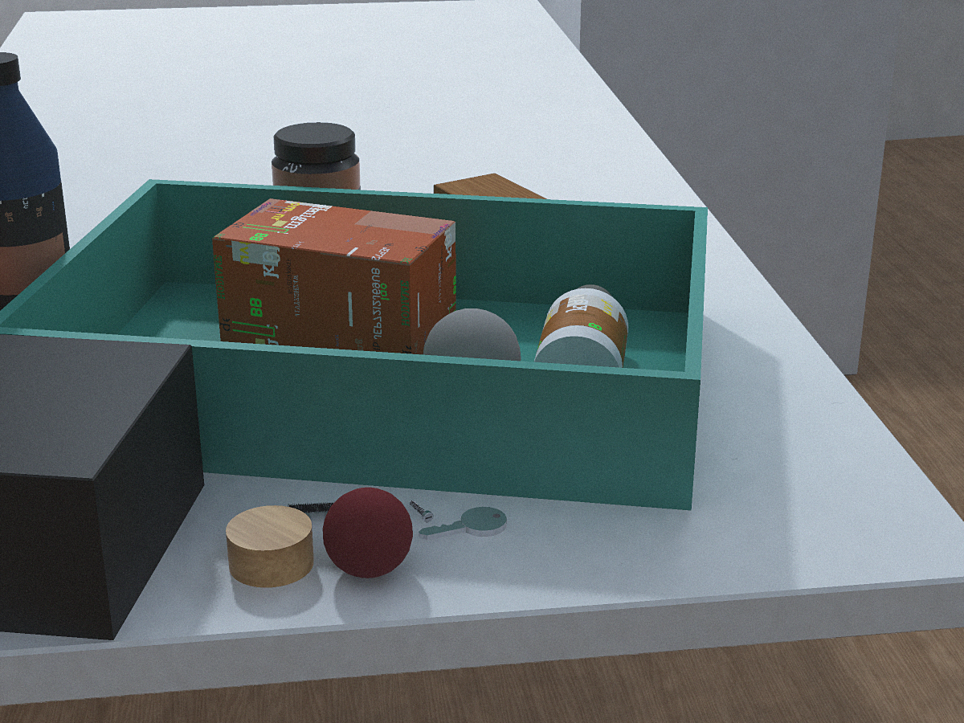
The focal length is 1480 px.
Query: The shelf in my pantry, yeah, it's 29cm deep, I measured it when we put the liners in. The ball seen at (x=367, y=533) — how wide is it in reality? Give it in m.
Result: roughly 0.042m
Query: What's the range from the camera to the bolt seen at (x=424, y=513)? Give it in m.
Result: roughly 0.75m
